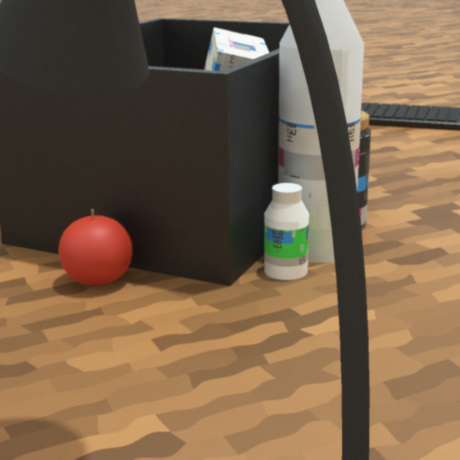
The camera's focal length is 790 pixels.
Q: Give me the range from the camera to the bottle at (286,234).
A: 81.4 centimetres
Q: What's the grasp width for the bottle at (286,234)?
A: 4.5 centimetres
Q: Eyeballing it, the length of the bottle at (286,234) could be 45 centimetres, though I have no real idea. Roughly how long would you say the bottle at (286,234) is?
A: 10.1 centimetres
